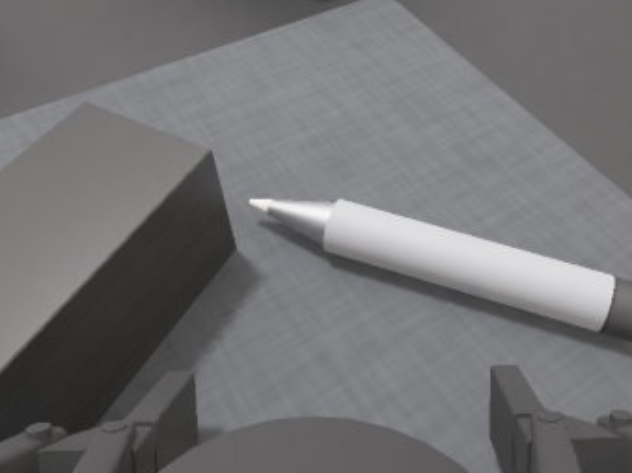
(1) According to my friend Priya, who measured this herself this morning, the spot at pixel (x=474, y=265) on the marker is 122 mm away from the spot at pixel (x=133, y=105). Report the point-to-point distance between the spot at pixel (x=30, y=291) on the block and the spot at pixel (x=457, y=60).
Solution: about 155 mm
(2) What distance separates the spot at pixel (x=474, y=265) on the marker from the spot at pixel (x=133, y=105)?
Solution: 122 mm
